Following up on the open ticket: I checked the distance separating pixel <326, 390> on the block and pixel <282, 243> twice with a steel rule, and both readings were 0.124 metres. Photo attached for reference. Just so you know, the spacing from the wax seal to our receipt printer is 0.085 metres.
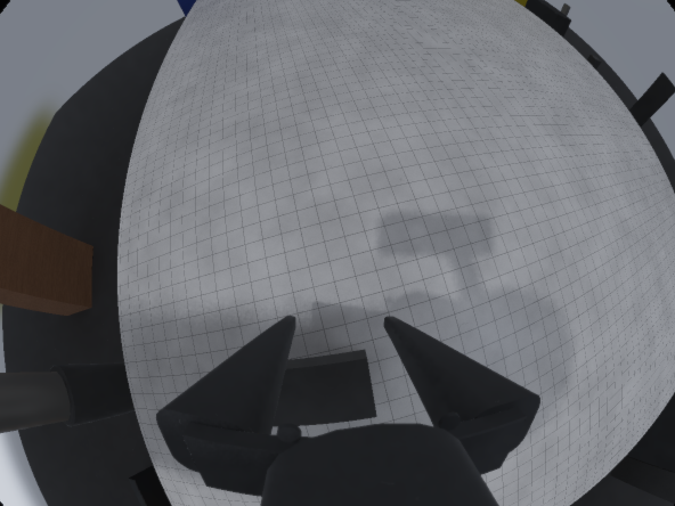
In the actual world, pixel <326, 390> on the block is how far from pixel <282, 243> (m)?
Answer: 0.124 metres
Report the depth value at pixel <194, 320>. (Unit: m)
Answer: 0.2 metres
